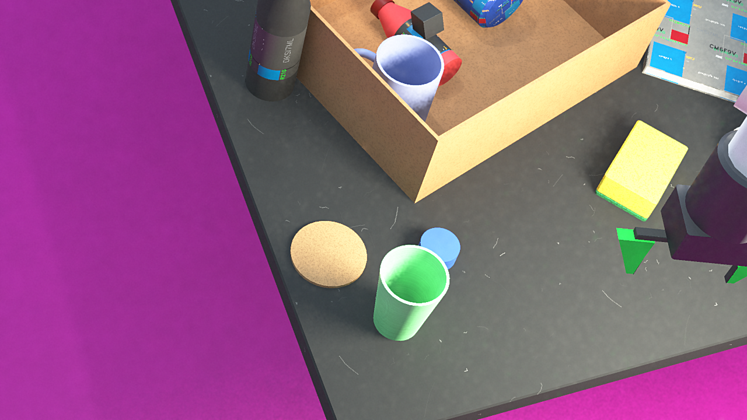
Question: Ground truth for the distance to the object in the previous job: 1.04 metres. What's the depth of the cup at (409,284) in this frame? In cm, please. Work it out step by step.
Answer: True size ≈ 10.4 cm
Opposite edges: (405, 339), (419, 246)
Apparent size = √((419 − 405)² + (339 − 246)²) = 94 px
Focal length ≈ 1250 px
Depth = focal length × true size ÷ apparent size = 1250 × 10.4 ÷ 94 = 138.3 cm
